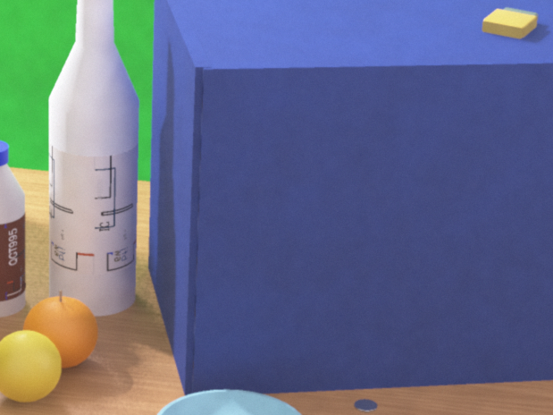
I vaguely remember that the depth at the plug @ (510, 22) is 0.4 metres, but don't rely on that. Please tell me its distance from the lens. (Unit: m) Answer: 1.59 metres
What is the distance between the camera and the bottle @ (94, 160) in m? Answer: 1.67 metres
